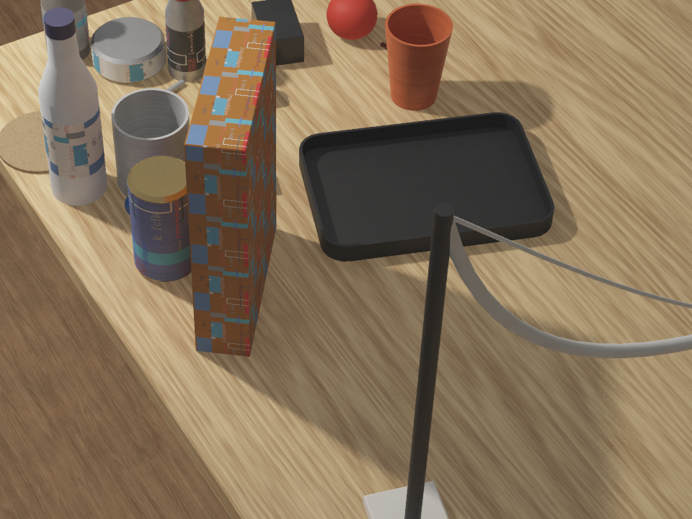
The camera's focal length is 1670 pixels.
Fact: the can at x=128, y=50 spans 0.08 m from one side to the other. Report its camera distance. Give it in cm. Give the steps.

Actual size = 8.0 cm (given)
Endpoints: (91, 50), (165, 50)
Size in the image = 165 - 91 = 74 px
Depth = focal length · actual size / size in the image = 1670 · 8.0 / 74 = 180.5 cm
